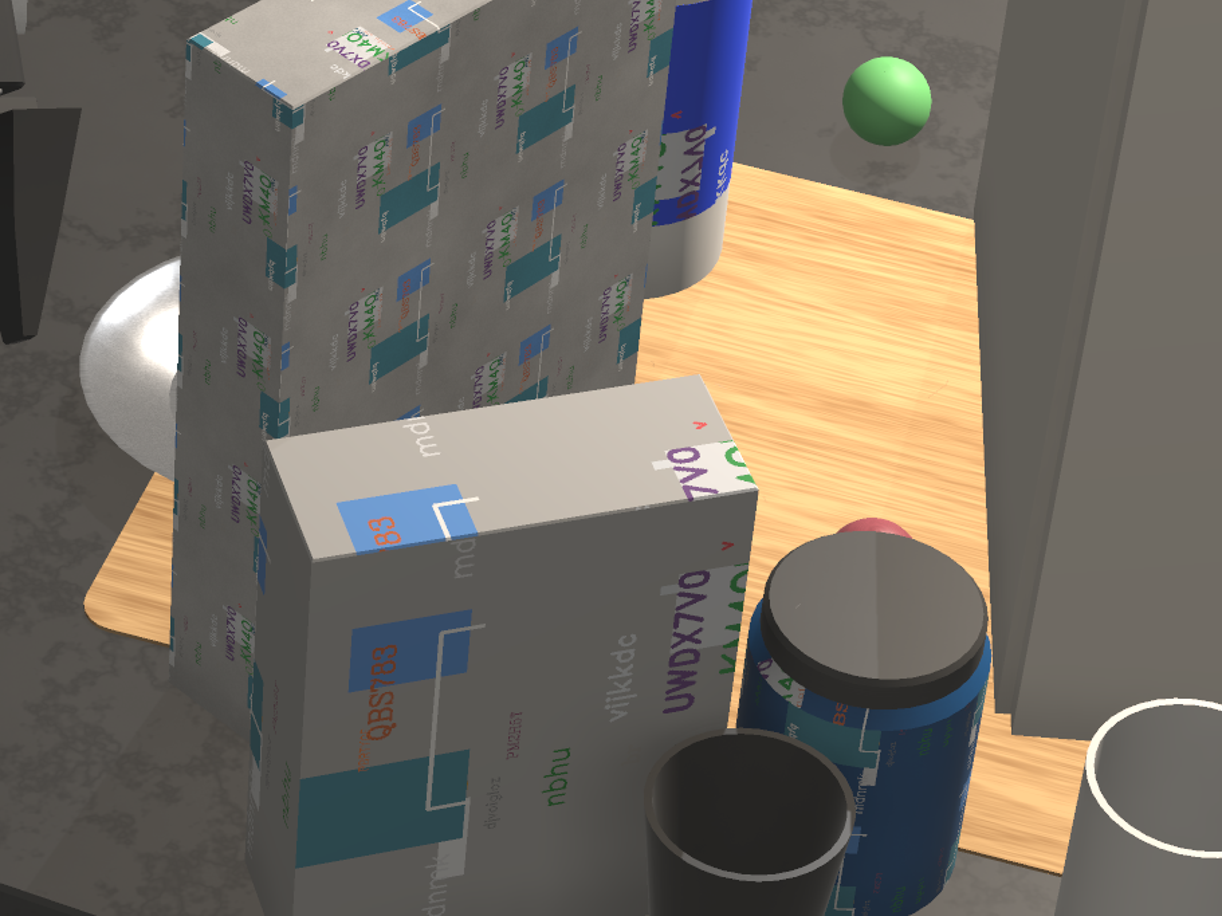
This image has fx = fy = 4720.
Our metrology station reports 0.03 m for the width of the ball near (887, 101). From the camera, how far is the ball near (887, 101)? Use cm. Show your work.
True size ≈ 3.0 cm (as stated)
Opposite edges: (843, 101), (931, 101)
Size in pixels = 931 − 843 = 88 px
Distance from the camera = focal length × true size ÷ size in pixels = 4720 × 3.0 ÷ 88 = 160.9 cm
